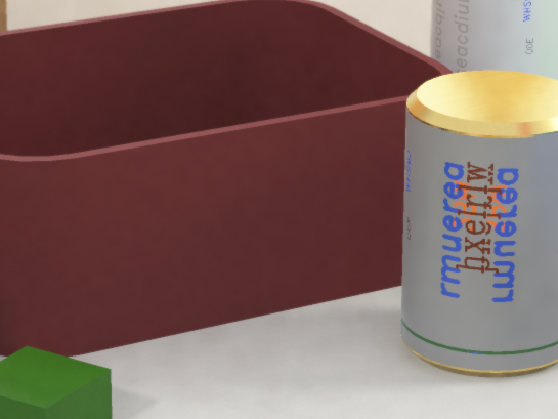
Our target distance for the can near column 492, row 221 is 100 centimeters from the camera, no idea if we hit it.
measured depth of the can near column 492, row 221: 99.5 centimeters
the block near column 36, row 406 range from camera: 94.3 centimeters
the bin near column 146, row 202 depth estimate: 103.5 centimeters
